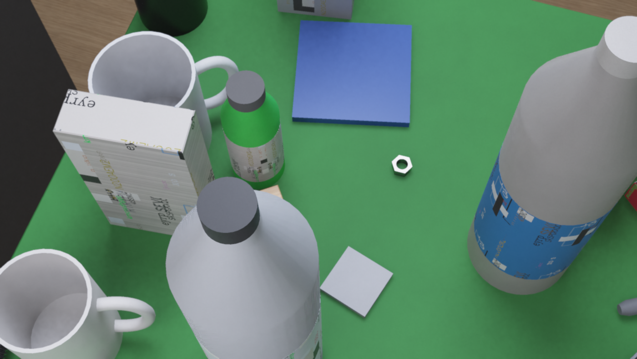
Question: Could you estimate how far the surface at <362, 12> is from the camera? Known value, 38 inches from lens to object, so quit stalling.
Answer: 38 inches.

